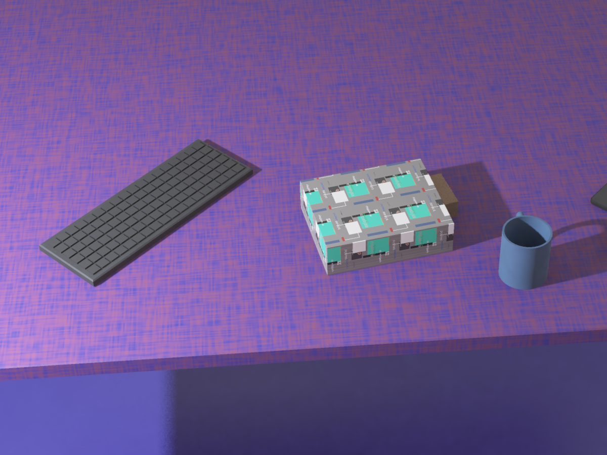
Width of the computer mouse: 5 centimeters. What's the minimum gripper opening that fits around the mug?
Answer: 7 centimeters.
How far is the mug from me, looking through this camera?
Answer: 203 centimeters.
